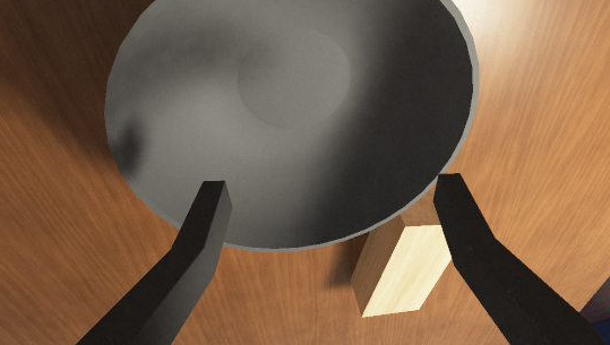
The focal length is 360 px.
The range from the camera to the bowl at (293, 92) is 188 mm.
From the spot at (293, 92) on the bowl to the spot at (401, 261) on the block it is 150 mm.
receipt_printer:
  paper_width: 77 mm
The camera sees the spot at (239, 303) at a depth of 324 mm.
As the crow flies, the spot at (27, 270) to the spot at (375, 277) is 229 mm.
